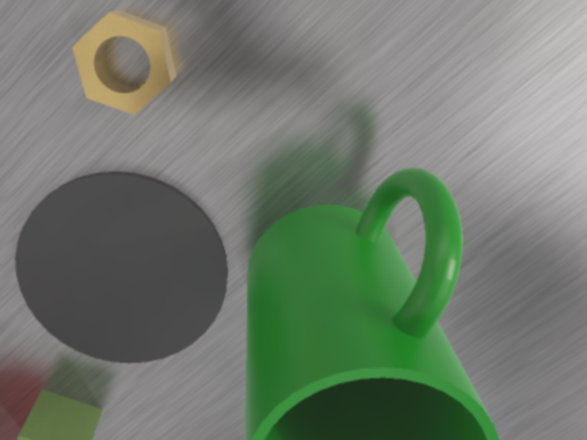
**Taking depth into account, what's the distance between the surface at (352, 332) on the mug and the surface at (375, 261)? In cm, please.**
4.9 centimeters

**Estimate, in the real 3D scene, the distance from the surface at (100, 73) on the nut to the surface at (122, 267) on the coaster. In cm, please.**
8.5 centimeters

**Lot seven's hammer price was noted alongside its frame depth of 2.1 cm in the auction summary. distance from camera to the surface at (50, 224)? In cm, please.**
24 centimeters

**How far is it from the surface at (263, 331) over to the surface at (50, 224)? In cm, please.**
11.3 centimeters

